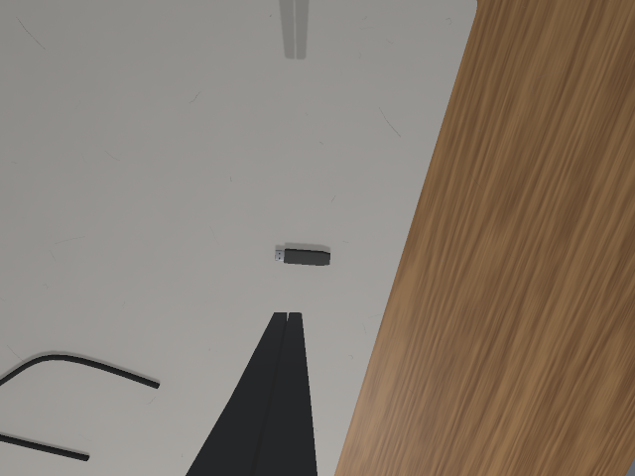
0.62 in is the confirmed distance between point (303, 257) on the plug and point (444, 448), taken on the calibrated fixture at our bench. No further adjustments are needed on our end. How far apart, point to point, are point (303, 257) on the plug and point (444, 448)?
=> I think there's been a mix-up: it looks like 8 in, not 0.62 in.
